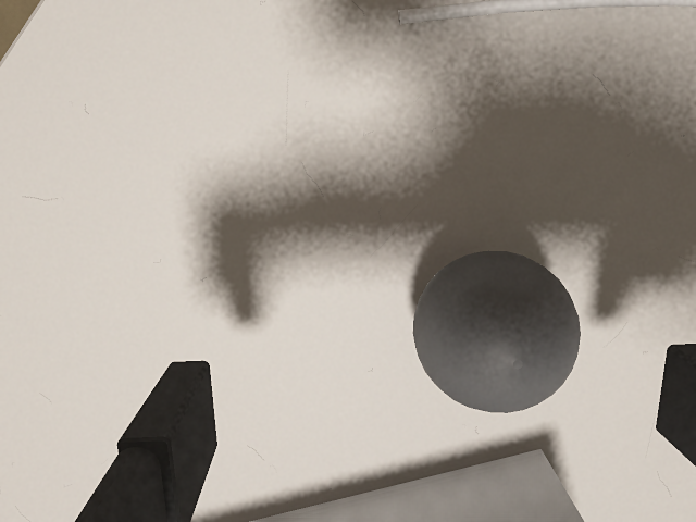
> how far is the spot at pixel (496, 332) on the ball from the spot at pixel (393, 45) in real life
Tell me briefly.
Approximately 89 mm.
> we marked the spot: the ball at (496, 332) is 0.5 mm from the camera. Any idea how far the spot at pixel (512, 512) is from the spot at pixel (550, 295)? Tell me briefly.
About 75 mm, straight-line.
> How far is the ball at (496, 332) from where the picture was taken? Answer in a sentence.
0.5 mm can't be right. It looks like about 129 mm.
